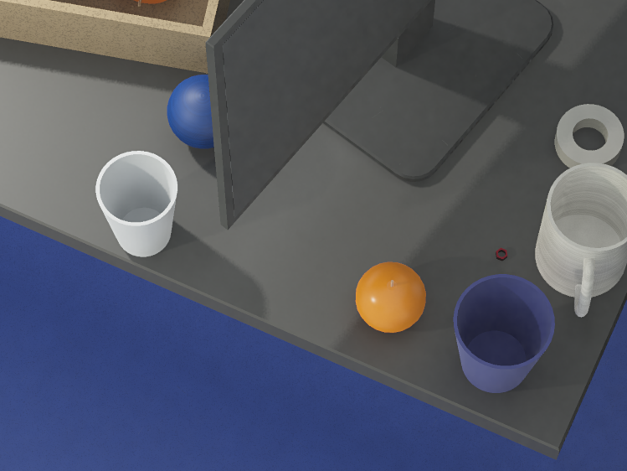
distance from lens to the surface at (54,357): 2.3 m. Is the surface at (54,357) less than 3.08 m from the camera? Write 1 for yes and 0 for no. 1
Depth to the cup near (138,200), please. The scene depth at the cup near (138,200) is 1.72 m.
